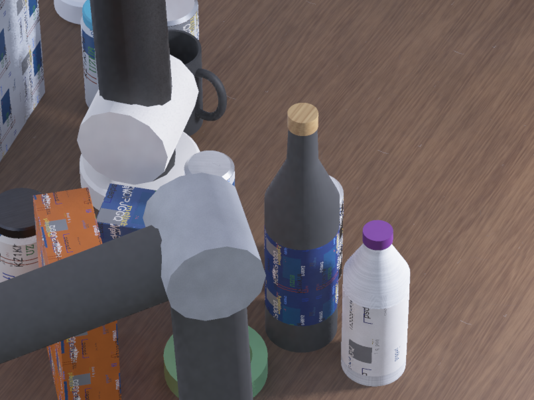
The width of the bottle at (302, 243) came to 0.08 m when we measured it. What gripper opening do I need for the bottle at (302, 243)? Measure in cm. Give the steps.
True size ≈ 8.0 cm (from the question)
Answer: 8.0 cm
